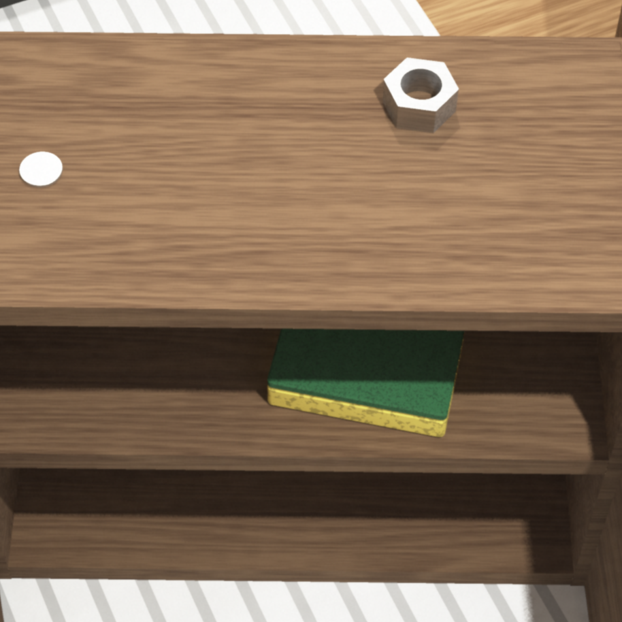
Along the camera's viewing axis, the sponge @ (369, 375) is 90cm out.
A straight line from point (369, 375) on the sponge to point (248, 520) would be 17.6cm long.
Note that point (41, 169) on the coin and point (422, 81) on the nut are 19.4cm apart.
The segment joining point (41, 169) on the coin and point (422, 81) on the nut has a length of 19.4cm.
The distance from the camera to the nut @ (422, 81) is 85.3cm.
